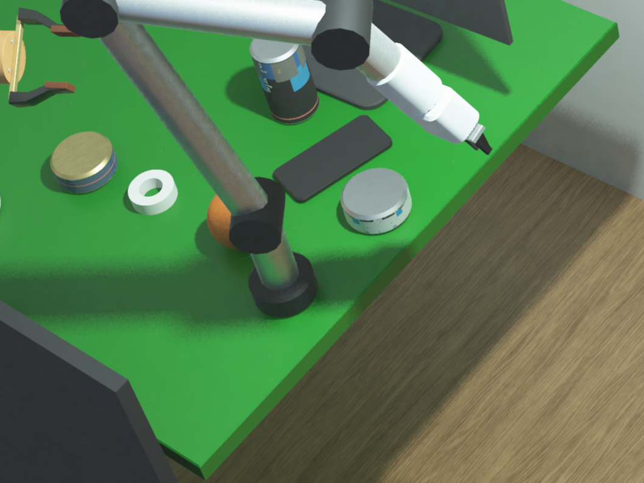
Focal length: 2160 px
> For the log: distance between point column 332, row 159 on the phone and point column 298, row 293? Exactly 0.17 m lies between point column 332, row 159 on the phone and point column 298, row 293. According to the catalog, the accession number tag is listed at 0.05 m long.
0.17 m
